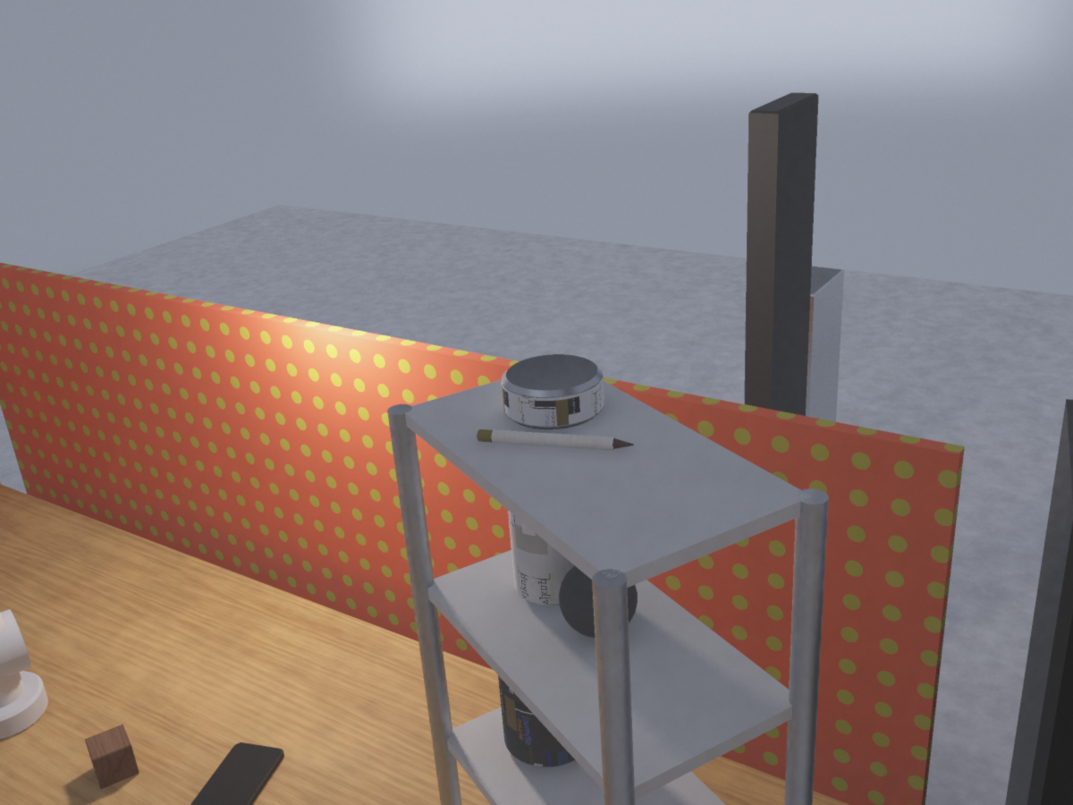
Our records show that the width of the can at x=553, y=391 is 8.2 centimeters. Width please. According to the information above, 8.2 centimeters.
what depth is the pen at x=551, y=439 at The depth is 84.8 centimeters.
